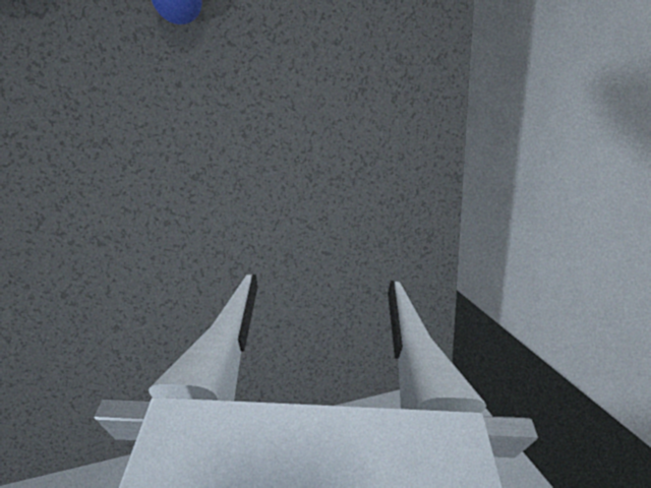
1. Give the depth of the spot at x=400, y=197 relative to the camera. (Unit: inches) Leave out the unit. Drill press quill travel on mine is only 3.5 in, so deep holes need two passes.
17.3
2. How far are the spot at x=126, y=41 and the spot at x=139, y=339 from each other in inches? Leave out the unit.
11.8
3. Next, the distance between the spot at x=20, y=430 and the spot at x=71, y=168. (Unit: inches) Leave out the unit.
12.2
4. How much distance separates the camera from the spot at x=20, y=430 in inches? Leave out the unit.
16.8
